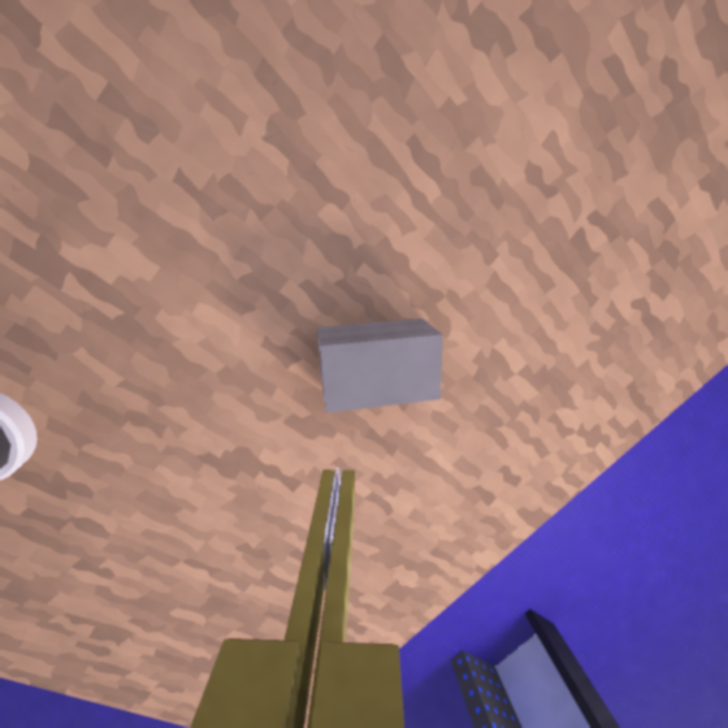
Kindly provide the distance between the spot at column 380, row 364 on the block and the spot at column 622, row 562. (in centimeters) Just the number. 182.9
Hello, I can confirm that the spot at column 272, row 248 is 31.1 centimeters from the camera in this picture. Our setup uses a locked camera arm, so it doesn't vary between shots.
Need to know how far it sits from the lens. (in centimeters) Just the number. 31.1
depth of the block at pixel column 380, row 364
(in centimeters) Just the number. 30.8
